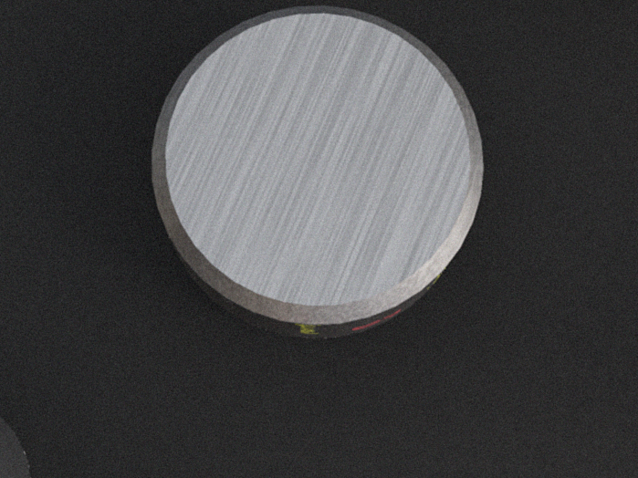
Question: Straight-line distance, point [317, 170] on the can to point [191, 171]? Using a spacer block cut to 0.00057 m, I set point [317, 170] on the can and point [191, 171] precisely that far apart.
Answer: 0.00057 m can't be right. It looks like about 0.032 m.

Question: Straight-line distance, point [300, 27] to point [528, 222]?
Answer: 0.085 m

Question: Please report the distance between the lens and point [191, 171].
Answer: 0.278 m

